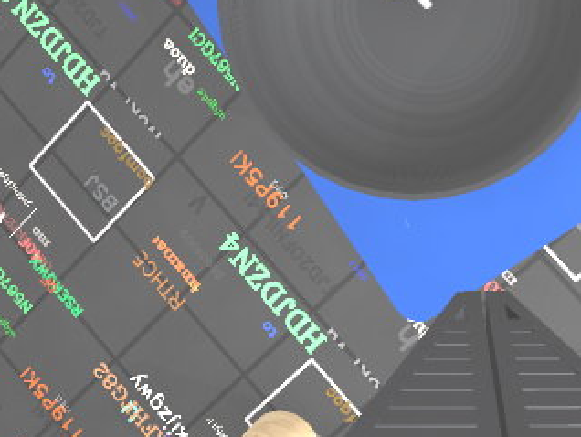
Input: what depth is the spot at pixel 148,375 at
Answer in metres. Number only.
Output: 0.473
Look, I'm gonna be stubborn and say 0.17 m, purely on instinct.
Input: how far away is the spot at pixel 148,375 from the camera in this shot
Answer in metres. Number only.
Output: 0.473
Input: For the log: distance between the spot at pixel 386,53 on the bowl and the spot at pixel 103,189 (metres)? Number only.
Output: 0.184
